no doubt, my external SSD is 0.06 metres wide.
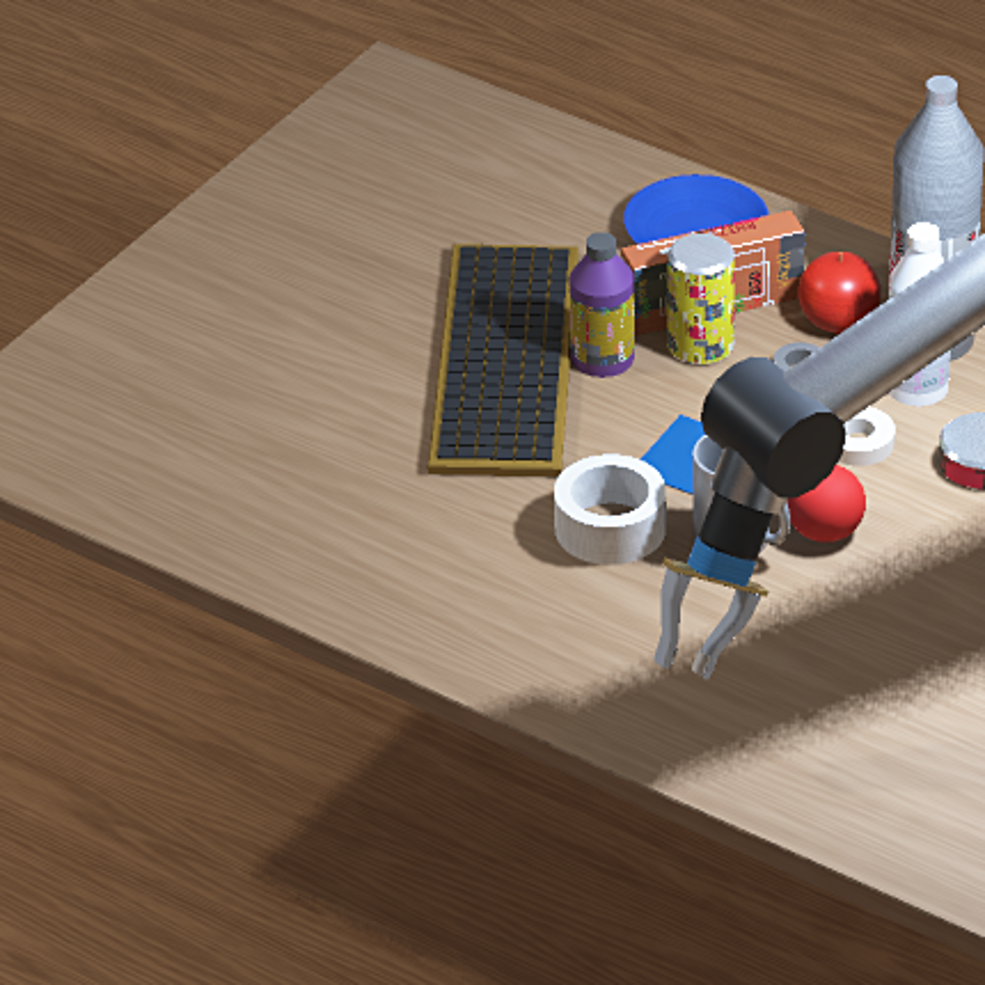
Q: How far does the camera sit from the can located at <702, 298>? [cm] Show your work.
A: Real size ≈ 6.1 cm
Endpoints: (670, 298), (731, 298)
Apparent size = 731 - 670 = 61 px
Focal length ≈ 4860 px
Distance from the camera = focal length · real size / apparent size = 4860 · 6.1 / 61 = 486.0 cm
